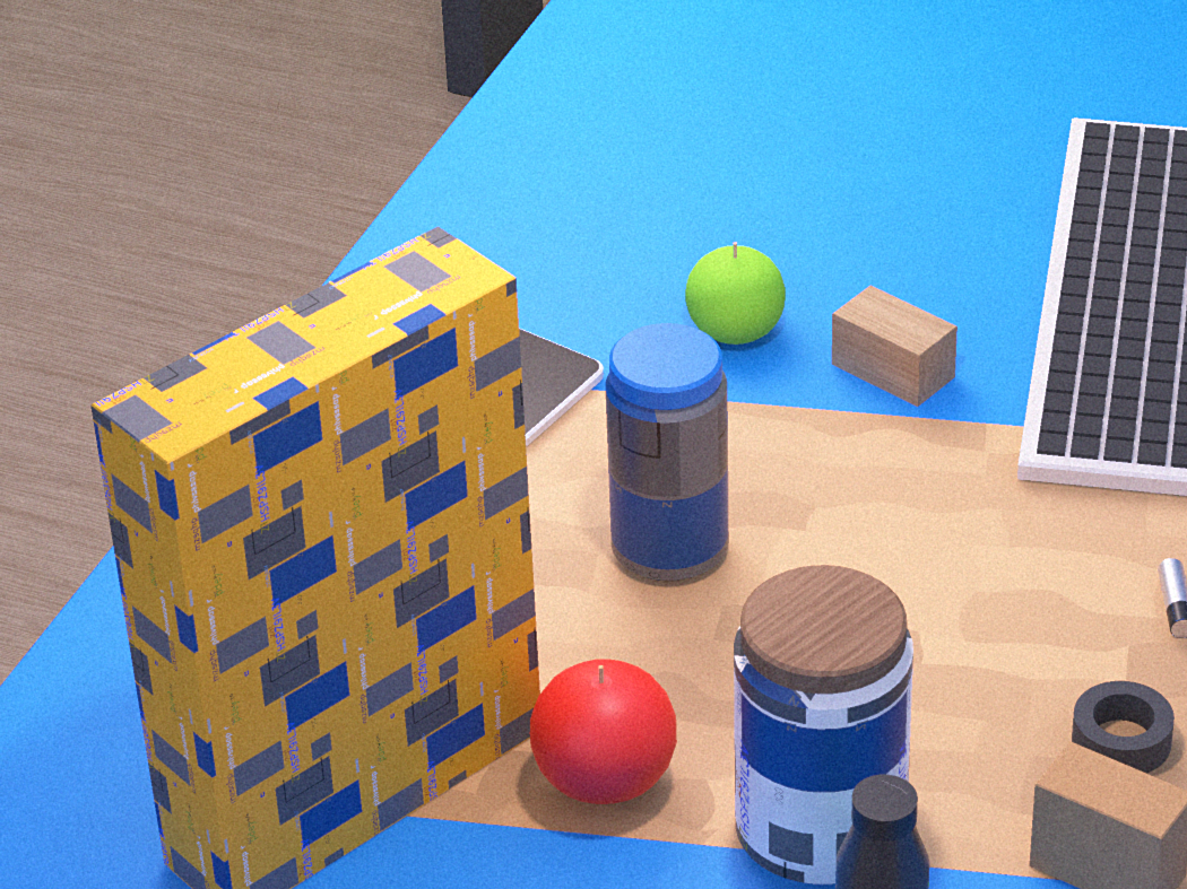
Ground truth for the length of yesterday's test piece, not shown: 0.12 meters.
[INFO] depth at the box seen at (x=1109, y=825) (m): 1.7
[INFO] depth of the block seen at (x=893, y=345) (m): 2
